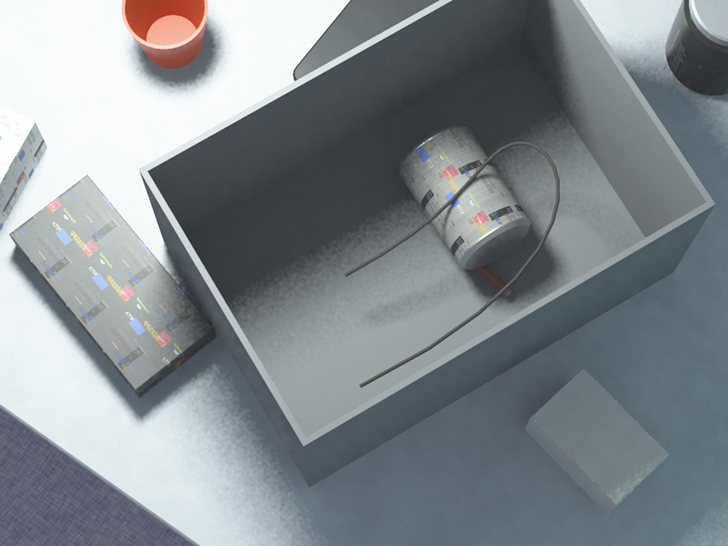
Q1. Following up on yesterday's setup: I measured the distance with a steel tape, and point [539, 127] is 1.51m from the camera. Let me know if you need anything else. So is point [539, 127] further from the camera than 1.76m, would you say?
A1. no

